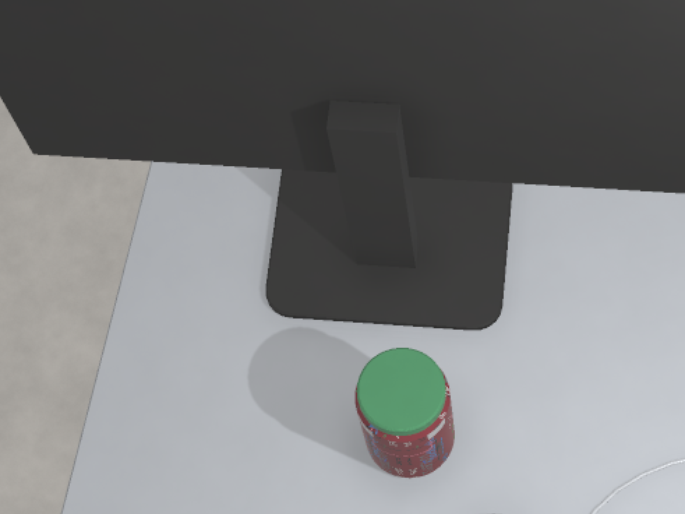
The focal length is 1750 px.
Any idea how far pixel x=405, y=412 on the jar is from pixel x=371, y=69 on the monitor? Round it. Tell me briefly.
Straight line: 0.3 m.
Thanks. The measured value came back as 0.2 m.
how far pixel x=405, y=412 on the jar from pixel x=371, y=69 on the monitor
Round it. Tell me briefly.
0.2 m, as you mentioned.
